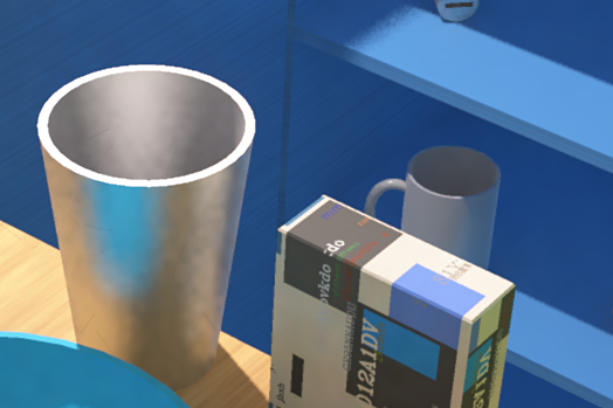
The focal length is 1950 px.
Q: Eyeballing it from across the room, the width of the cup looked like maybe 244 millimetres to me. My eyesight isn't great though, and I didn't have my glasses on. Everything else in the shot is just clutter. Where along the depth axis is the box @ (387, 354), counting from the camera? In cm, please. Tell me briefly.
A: 64.8cm.
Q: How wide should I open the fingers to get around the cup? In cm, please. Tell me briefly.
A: Maybe 6.5cm.
